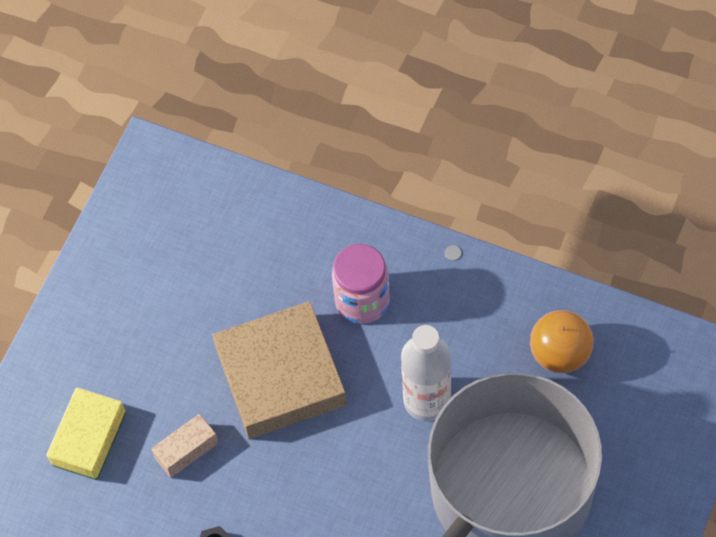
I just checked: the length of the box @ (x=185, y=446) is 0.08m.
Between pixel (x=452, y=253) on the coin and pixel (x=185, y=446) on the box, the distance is 0.45m.
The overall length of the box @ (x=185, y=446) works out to 0.08m.
